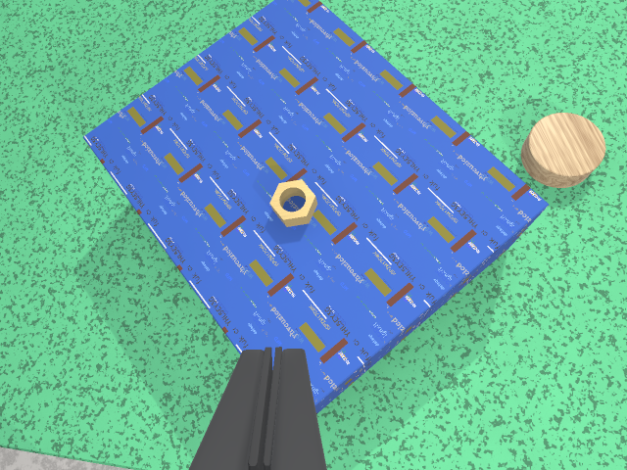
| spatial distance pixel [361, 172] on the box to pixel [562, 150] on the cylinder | 18.4 cm |
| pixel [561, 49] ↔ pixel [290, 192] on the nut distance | 31.3 cm |
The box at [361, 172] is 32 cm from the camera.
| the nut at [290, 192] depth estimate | 31.4 cm |
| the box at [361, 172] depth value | 32 cm |
